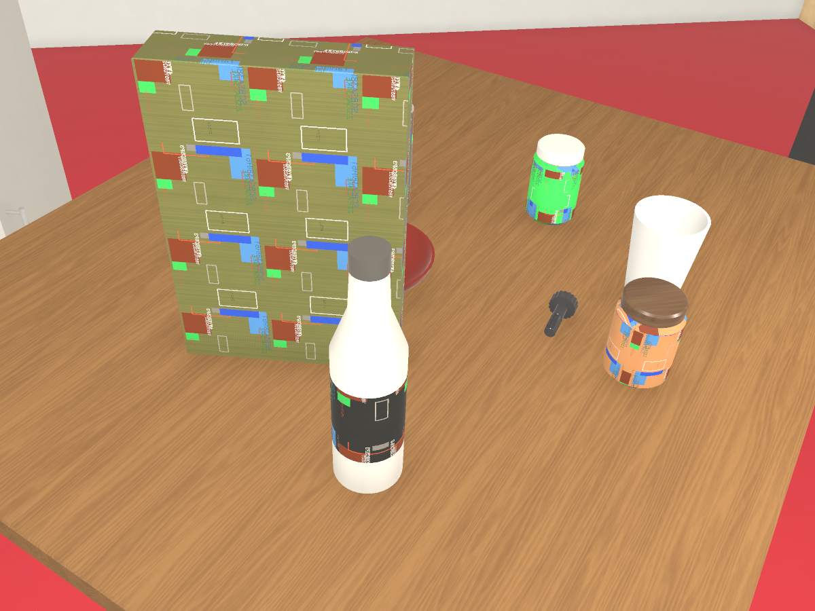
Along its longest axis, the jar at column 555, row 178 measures 10.8 centimetres.
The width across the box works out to 20.9 centimetres.
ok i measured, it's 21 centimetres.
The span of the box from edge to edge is 21 centimetres.
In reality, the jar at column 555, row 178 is 5.8 centimetres wide.
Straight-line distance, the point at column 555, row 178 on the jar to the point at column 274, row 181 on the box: 40.3 centimetres.
